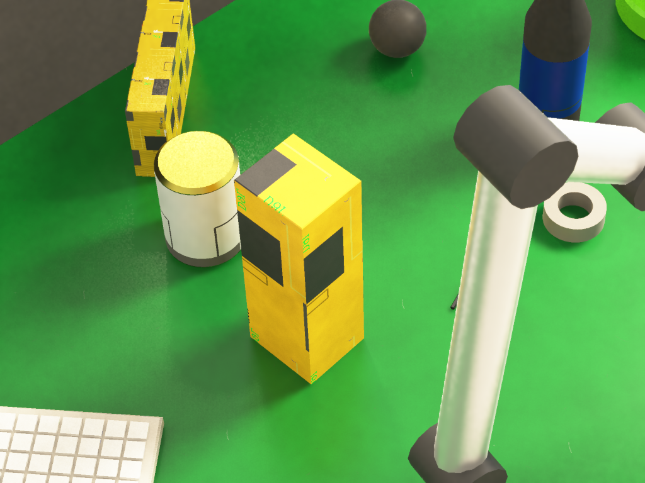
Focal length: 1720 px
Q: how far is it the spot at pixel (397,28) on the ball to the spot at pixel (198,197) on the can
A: Roughly 0.32 metres in a straight line.
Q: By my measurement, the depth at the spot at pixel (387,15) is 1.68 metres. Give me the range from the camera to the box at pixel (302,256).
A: Depth: 1.34 metres.
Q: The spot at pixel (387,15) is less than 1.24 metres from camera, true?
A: no
